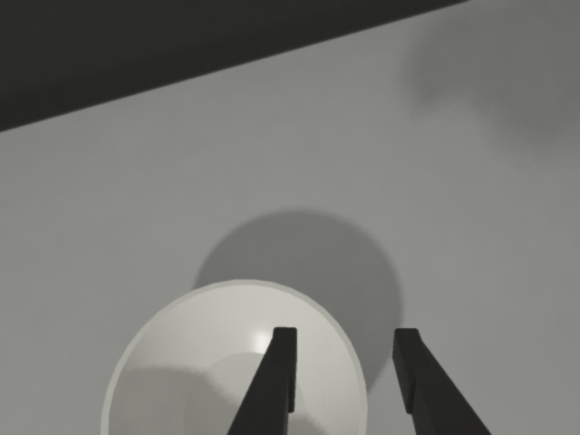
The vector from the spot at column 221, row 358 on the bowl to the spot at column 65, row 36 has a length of 494 millimetres.
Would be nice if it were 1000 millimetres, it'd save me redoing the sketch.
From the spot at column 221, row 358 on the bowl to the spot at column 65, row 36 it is 494 millimetres.
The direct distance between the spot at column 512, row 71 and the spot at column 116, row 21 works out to 464 millimetres.
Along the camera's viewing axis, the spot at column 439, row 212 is 282 millimetres out.
